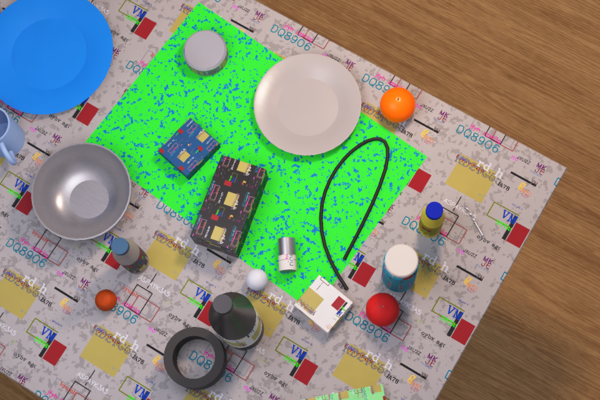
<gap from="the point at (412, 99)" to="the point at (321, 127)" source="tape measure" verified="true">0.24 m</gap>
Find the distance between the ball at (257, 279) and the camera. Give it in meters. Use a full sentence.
The ball at (257, 279) is at a depth of 2.52 m.

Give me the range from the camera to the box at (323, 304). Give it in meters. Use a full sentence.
The camera sees the box at (323, 304) at a depth of 2.51 m.

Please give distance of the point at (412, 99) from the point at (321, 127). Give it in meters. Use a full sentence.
As the crow flies, the point at (412, 99) to the point at (321, 127) is 0.24 m.

